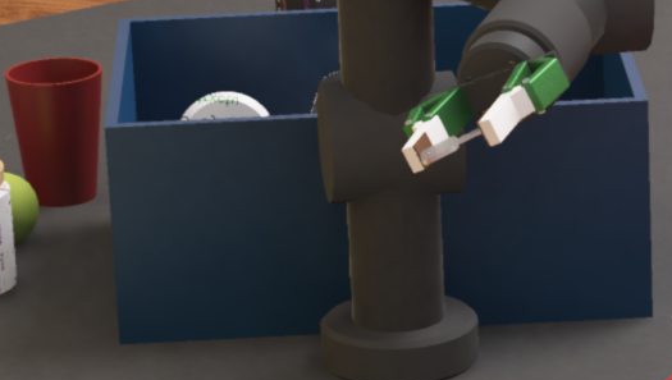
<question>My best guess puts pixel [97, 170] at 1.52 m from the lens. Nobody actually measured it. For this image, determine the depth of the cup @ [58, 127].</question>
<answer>About 3.08 m</answer>
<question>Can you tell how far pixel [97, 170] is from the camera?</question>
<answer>About 3.2 m</answer>
